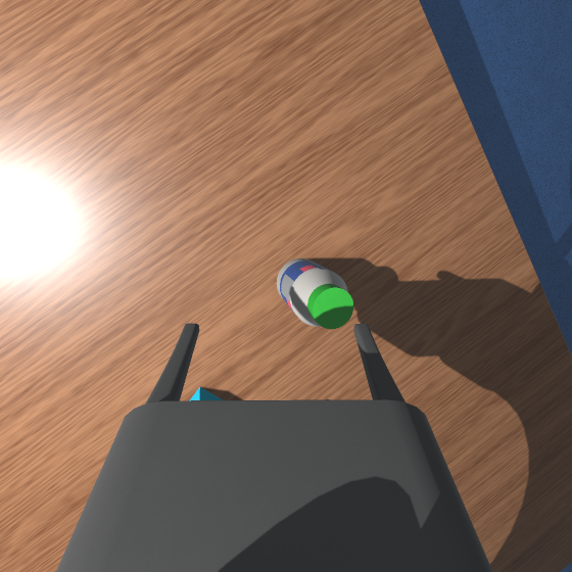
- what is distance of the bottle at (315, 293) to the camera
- Roughly 24.3 centimetres.
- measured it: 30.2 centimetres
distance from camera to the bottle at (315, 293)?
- 30.2 centimetres from the camera.
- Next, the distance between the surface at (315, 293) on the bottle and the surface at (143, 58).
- Straight line: 27.4 centimetres.
